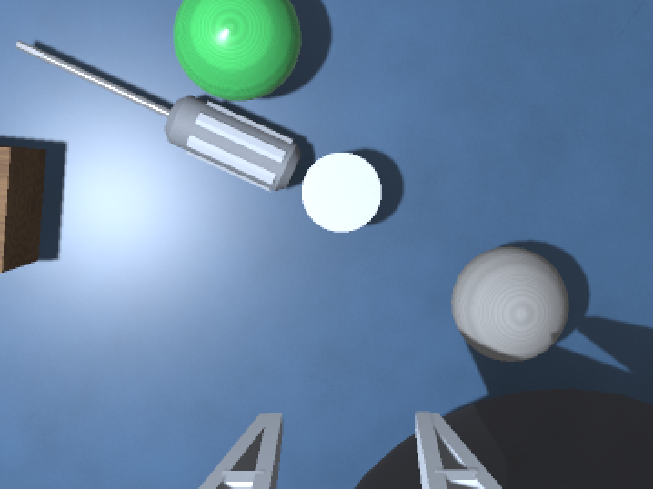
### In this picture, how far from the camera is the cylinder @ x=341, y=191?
28.3 cm

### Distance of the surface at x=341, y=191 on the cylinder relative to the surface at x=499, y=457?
11.3 cm

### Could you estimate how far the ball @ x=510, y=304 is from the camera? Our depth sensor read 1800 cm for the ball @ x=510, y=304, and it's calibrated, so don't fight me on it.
About 26.8 cm, going by the photo. Is 1800 cm a typo?

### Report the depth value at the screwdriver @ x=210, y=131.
28.3 cm

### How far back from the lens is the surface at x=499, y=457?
30.2 cm

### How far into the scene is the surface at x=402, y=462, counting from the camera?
29.7 cm

